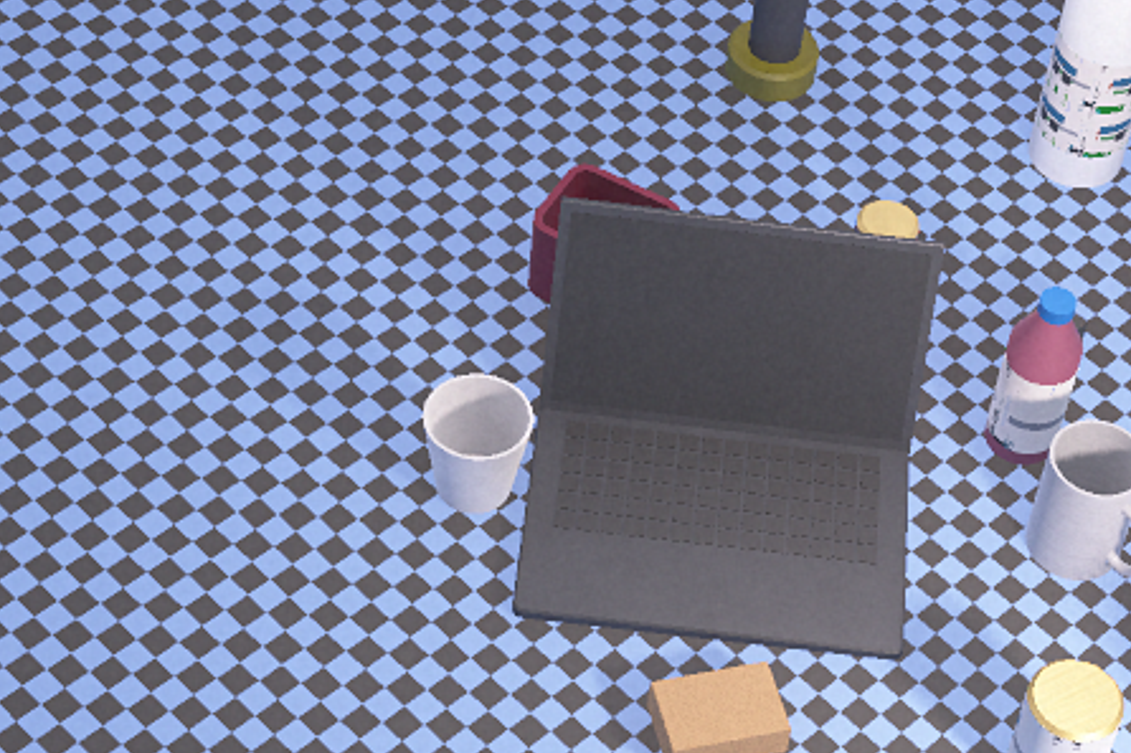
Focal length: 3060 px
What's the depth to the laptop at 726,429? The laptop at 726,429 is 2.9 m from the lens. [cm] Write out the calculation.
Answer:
Depth ≈ 290.0 cm (from the question)
Answer: 290.0 cm
